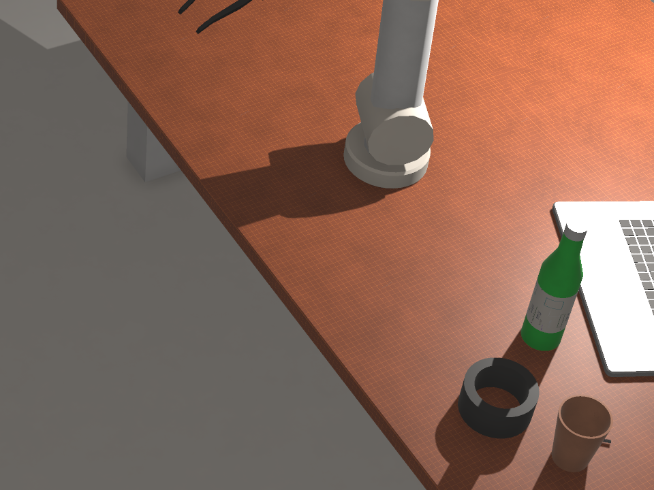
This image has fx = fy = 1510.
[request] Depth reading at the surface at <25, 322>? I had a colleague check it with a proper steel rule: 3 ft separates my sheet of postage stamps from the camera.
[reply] approximately 11 ft
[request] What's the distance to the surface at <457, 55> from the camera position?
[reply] approximately 9 ft
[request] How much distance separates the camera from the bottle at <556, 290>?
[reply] approximately 7 ft
